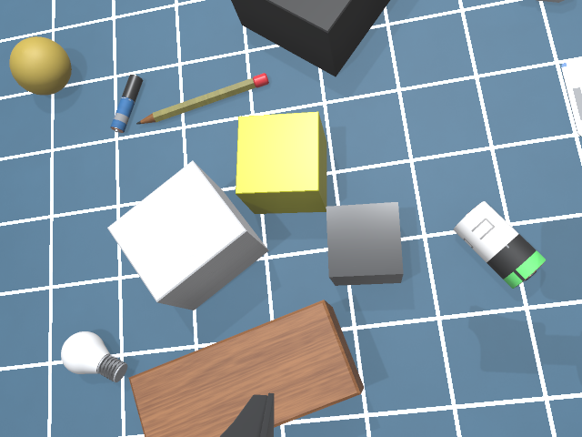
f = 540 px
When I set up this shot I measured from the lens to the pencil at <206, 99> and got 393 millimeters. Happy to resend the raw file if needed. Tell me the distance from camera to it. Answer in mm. 393
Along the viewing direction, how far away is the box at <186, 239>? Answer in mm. 310
